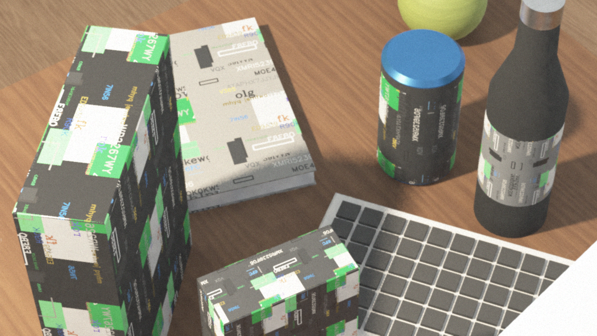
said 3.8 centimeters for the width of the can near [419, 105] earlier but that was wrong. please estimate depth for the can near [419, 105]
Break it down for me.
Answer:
Actual size ≈ 6.5 cm
Edge pixels: (378, 104), (460, 108)
Apparent size = √((460 − 378)² + (108 − 104)²) = 82 px
Focal length ≈ 1370 px
Distance from the camera = focal length × actual size / apparent size = 1370 × 6.5 / 82 = 108.6 cm
